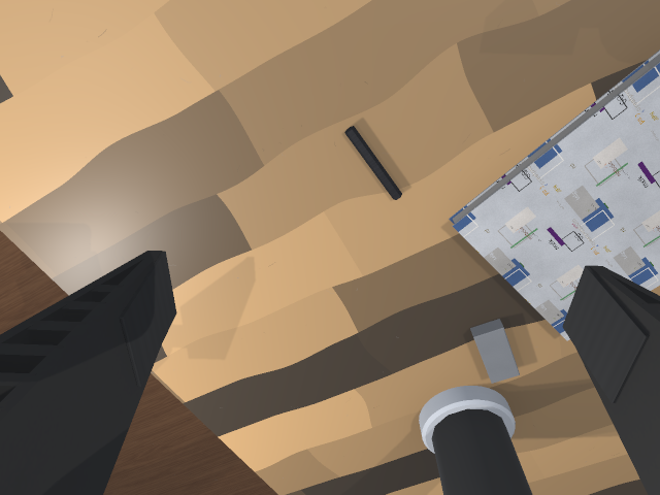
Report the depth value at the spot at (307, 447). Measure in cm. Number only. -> 48.1
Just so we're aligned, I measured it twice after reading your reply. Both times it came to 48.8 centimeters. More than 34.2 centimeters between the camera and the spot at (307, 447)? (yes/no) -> Yes
